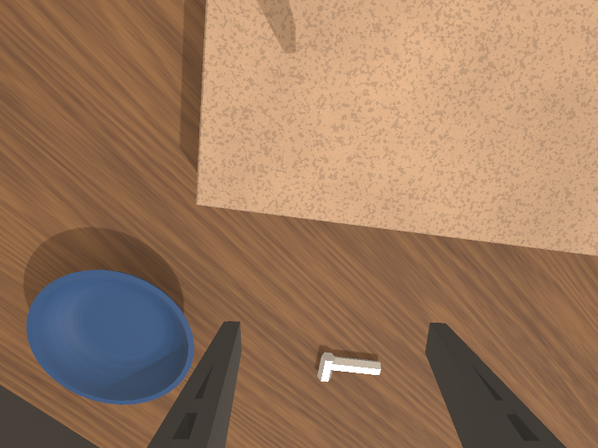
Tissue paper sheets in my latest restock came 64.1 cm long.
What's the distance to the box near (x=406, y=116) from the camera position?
approx. 15.7 cm

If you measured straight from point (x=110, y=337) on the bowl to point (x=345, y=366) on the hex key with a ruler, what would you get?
approx. 13.4 cm

